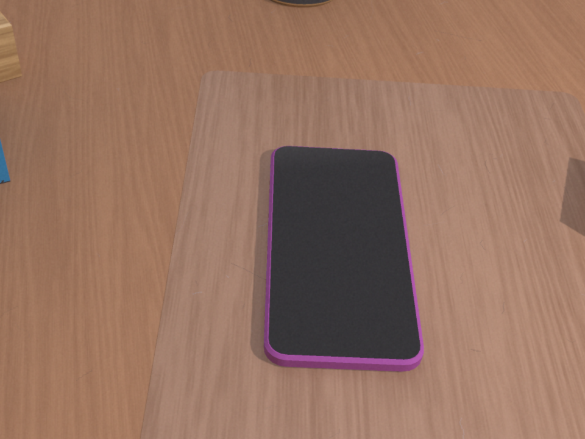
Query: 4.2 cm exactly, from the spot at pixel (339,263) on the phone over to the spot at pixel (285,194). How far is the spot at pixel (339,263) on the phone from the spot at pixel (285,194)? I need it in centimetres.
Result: It's 4.2 cm.
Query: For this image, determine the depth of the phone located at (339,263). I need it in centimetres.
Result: Depth: 29.5 cm.
